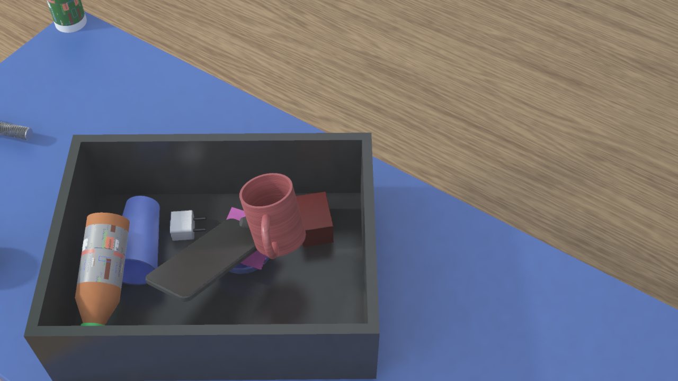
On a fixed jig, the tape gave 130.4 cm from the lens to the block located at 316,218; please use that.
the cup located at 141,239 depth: 125.4 cm
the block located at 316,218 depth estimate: 130.4 cm
